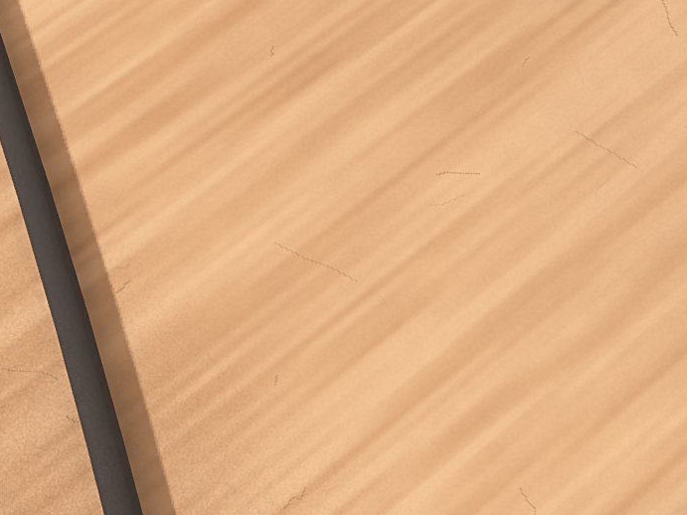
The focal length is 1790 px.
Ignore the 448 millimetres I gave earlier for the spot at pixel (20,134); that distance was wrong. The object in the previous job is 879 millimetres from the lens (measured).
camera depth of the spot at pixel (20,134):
351 millimetres
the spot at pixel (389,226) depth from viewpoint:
346 millimetres
